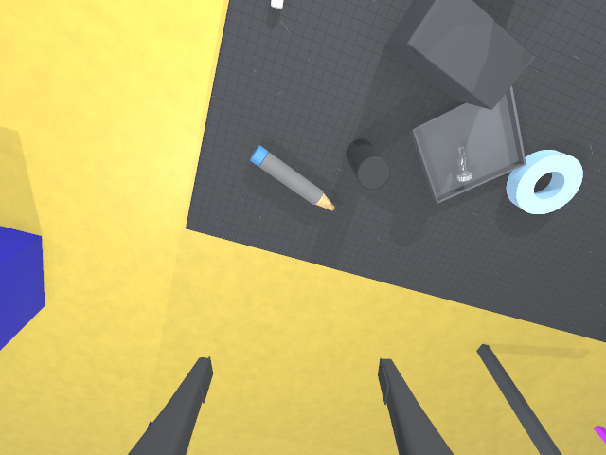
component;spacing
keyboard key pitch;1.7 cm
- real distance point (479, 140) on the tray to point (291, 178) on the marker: 20.3 cm
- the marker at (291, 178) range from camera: 33.6 cm
